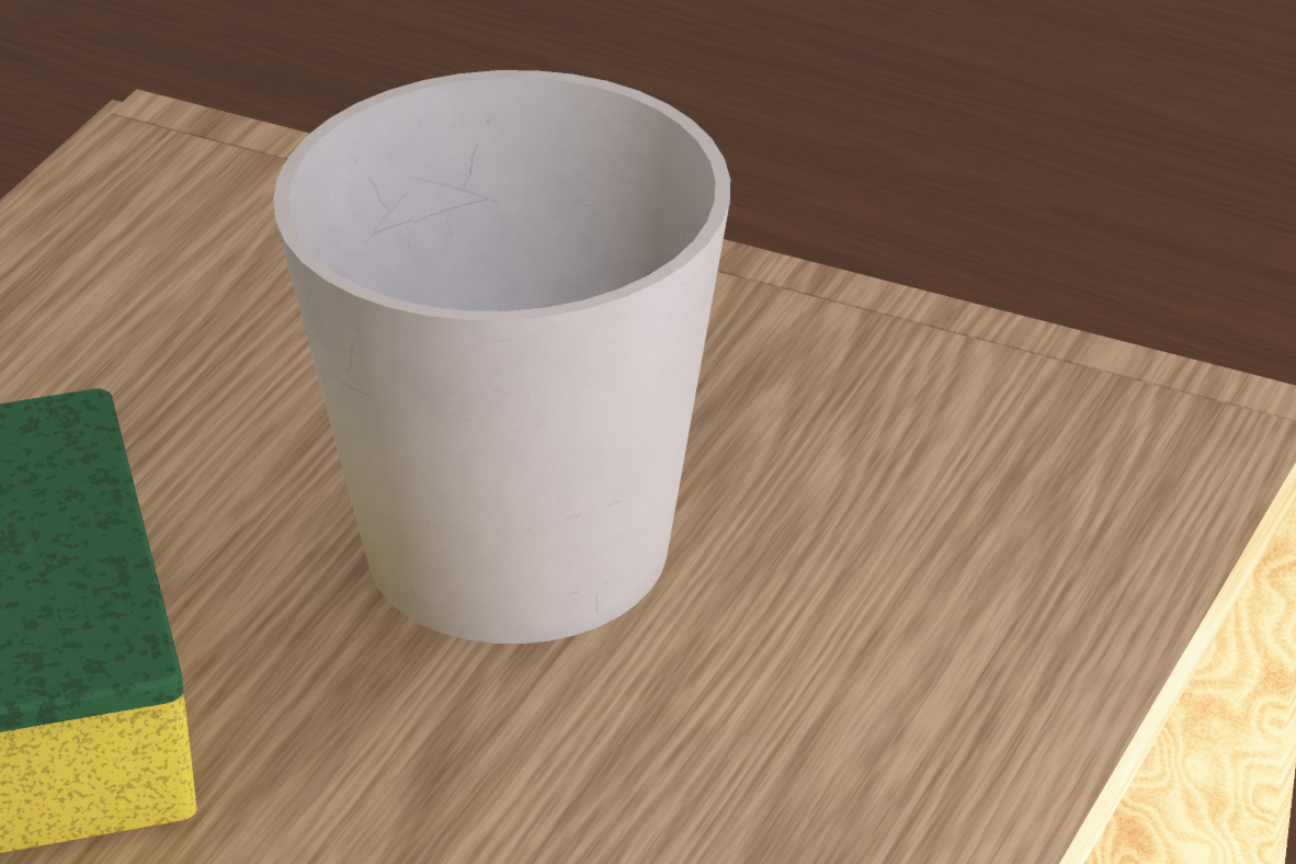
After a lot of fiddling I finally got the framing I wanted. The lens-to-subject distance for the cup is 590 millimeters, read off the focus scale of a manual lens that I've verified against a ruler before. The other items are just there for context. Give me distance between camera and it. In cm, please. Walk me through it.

Distance ≈ 59.0 cm (your figure)
There's nothing to calculate: the depth is 59.0 cm.
